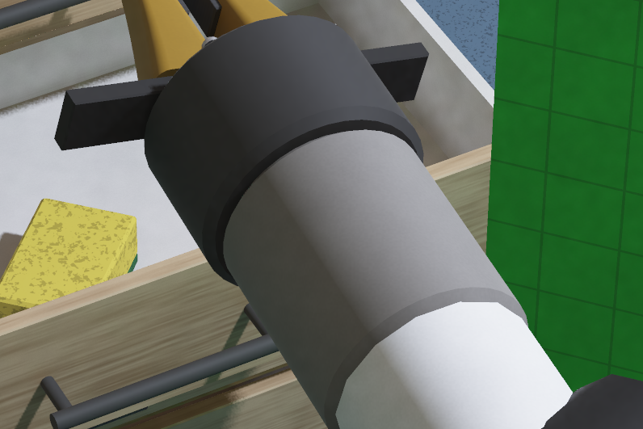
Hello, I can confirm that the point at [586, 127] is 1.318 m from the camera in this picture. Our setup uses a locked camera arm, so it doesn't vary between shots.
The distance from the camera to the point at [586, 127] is 1.318 m.
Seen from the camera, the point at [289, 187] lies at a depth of 0.827 m.
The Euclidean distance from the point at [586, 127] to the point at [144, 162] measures 0.623 m.
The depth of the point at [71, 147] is 0.858 m.
